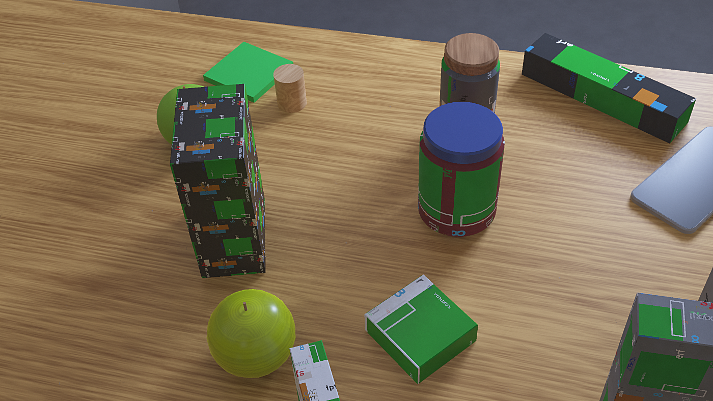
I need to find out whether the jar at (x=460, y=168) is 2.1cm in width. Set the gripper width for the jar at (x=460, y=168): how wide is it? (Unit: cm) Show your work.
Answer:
Distance from the camera ≈ 82.5 cm
Edge pixels: (418, 168), (501, 170)
Size in pixels = sqrt((501 - 418)^2 + (170 - 168)^2) = 83 px
Focal length ≈ 850 px
Real size = distance from the camera * size in pixels / focal length = 82.5 * 83 / 850 = 8.1 cm
